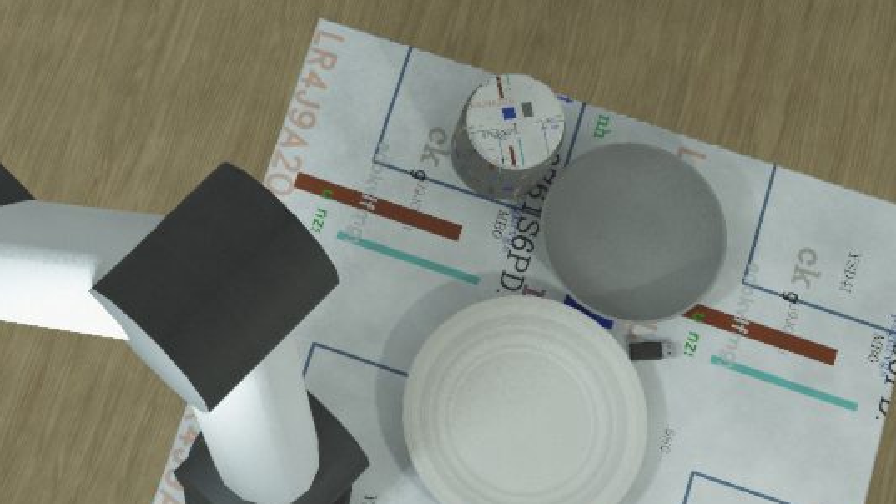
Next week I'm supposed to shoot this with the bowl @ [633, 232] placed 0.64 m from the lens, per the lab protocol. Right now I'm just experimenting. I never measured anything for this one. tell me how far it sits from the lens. 1.92 m
